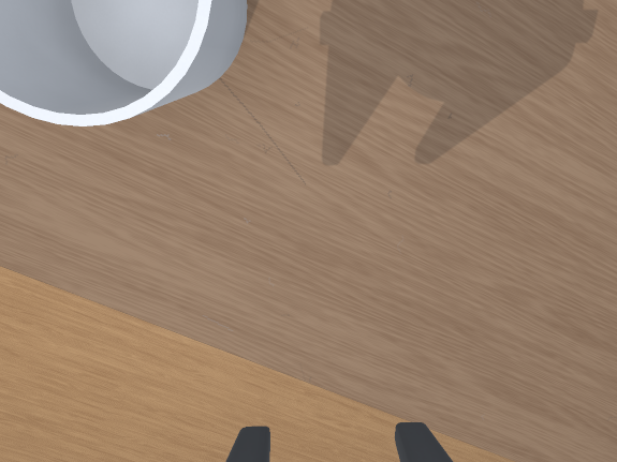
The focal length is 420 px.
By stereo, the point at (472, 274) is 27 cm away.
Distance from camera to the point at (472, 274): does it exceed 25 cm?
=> Yep
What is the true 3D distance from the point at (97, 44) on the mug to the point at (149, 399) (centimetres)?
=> Approx. 143 cm
